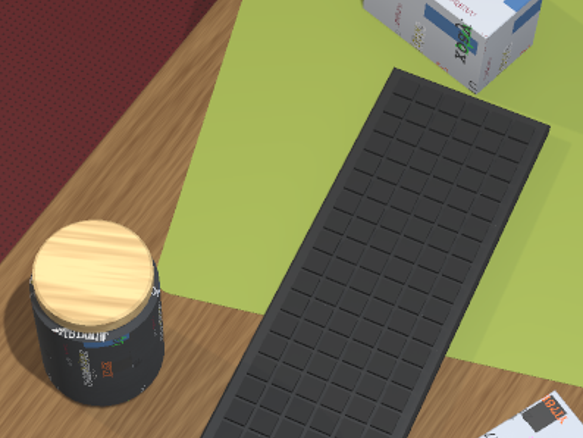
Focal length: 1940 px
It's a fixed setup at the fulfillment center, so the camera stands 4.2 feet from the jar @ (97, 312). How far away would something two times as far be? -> That would be 8.4 feet.
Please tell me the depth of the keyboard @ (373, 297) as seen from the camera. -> 4.6 feet from the camera.
